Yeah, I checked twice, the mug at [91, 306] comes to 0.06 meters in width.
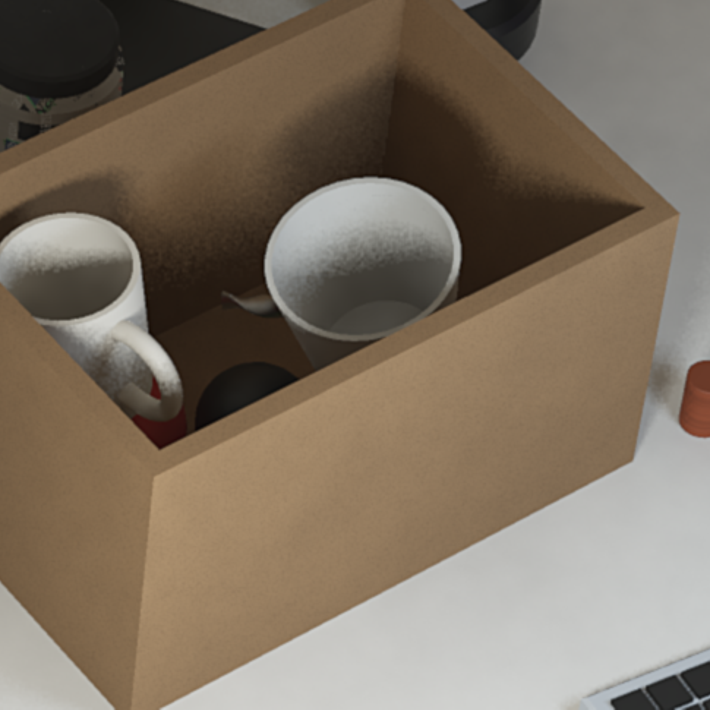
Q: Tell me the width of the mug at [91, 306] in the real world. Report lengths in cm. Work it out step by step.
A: Physical size = 6.0 cm, as given
There's nothing to calculate: the width is 6.0 cm.
